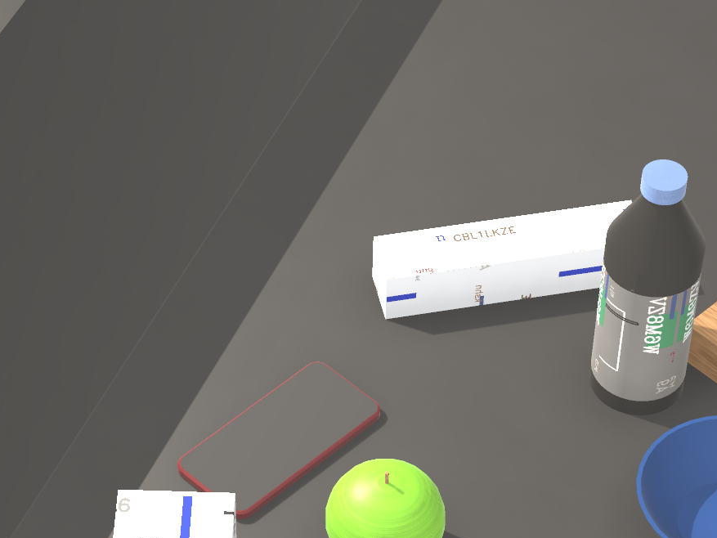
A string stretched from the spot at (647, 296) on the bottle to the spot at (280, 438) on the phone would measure 0.27 meters.
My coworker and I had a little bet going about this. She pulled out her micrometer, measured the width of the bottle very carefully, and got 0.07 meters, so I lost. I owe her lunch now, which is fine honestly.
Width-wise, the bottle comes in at 0.07 meters.
